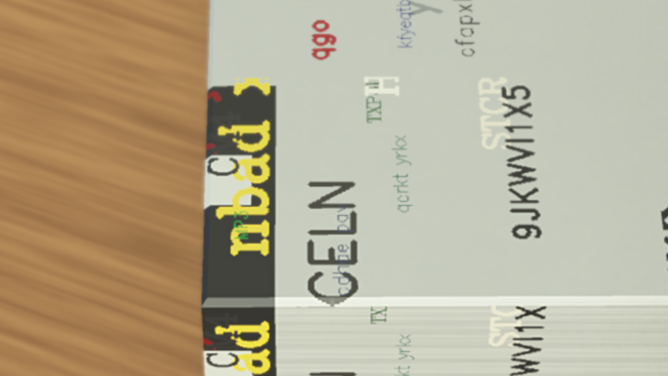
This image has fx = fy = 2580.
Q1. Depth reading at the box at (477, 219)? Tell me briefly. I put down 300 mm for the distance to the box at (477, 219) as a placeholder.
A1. 316 mm, roughly.

